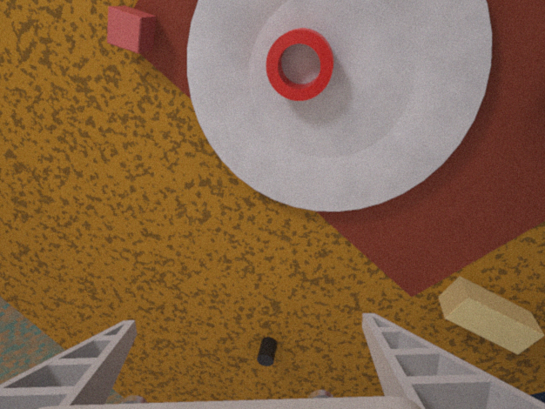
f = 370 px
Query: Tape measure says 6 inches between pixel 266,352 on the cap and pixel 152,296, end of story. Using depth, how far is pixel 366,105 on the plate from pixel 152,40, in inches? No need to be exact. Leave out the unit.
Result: 7
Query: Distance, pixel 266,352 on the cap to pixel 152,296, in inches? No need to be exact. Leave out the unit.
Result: 6
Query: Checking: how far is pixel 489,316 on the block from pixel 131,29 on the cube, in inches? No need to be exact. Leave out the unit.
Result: 15
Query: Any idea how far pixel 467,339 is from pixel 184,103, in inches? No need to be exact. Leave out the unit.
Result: 15
